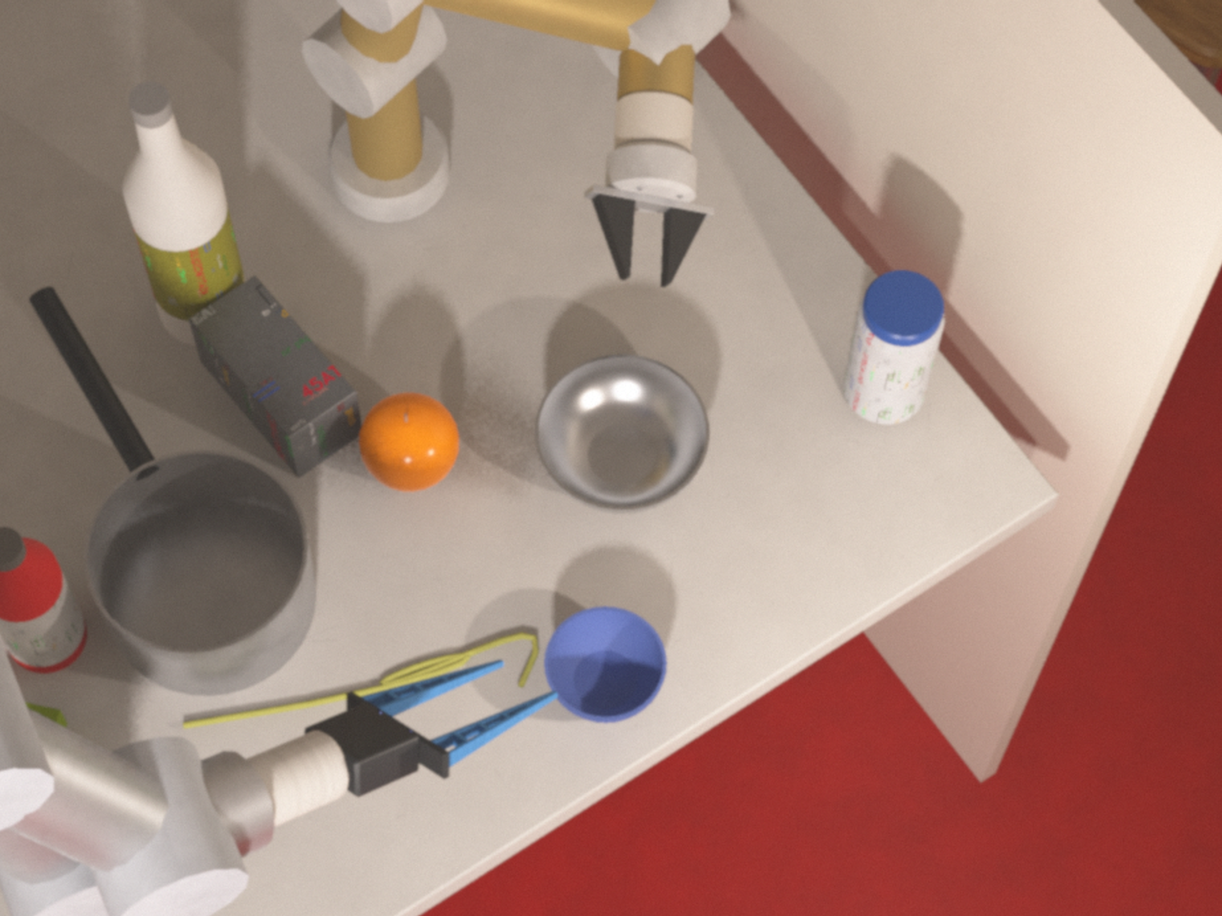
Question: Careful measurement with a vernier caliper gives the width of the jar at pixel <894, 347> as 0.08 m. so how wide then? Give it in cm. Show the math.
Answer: Physical size = 8.0 cm, as given
There's nothing to calculate: the width is 8.0 cm.
